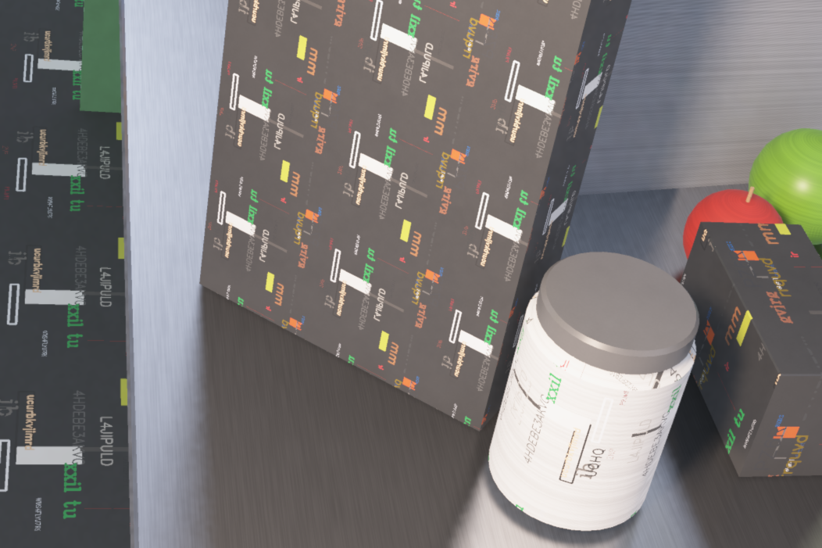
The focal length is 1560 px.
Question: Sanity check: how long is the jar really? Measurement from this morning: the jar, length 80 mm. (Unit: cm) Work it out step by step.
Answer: Physical size ≈ 8.0 cm (as stated)
There's nothing to calculate: the length is 8.0 cm.
